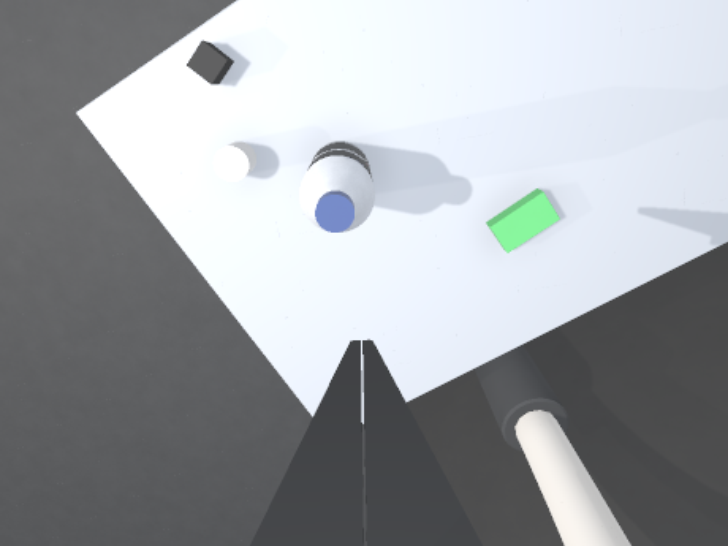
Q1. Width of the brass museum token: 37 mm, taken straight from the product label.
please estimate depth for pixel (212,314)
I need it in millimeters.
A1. ~1354 mm

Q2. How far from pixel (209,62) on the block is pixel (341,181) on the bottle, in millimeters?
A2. ~201 mm

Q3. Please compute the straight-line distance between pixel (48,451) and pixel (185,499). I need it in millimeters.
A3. ~468 mm

